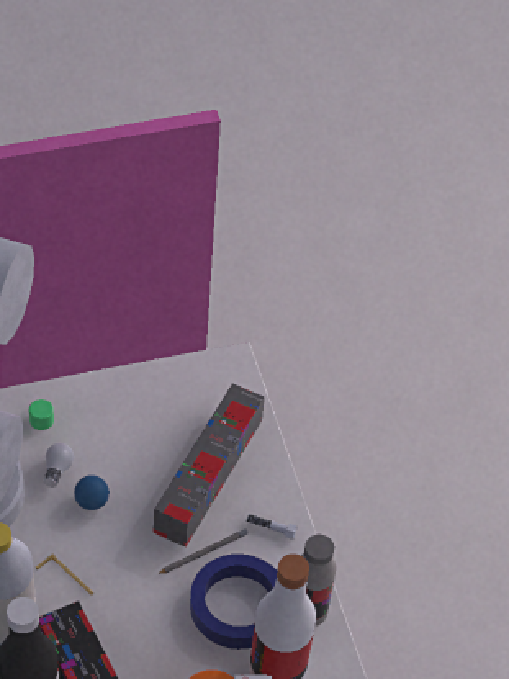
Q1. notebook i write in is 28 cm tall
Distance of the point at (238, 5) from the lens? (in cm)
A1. 385 cm.

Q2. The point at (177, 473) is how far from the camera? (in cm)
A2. 196 cm.

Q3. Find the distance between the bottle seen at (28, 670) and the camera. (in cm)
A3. 168 cm.

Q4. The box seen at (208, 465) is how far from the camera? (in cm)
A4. 197 cm.

